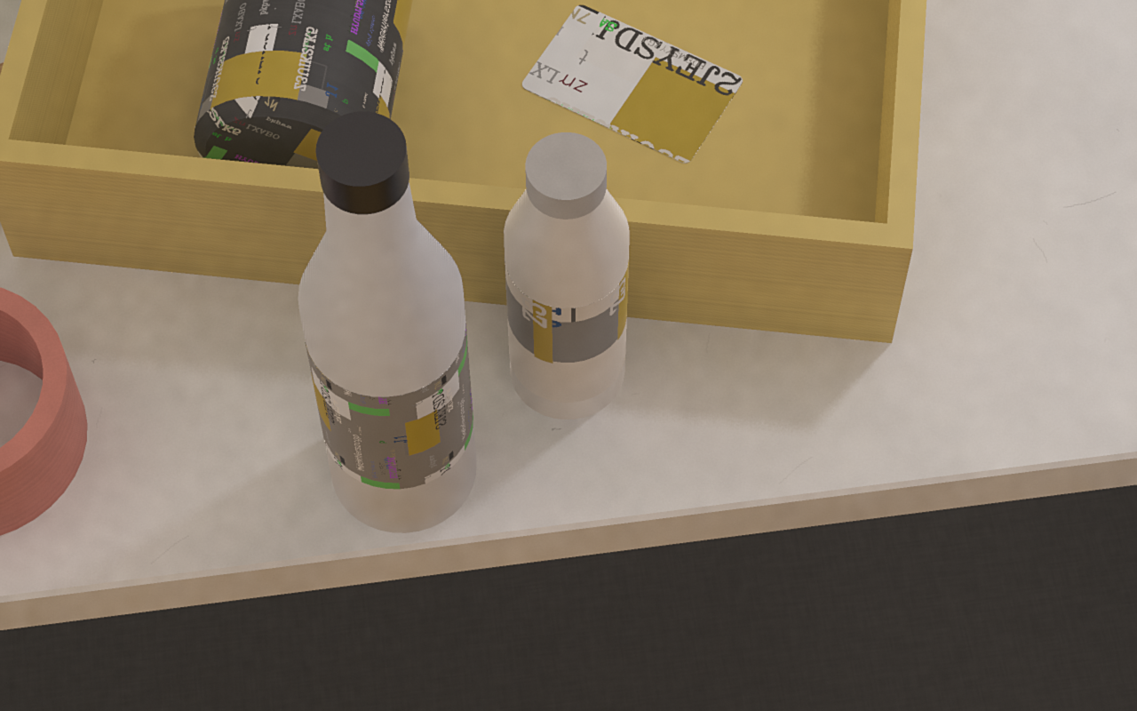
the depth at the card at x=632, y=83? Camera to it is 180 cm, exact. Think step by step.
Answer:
Distance from the camera = 180.0 cm (as stated)
No estimate is needed, so the answer is 180.0 cm.
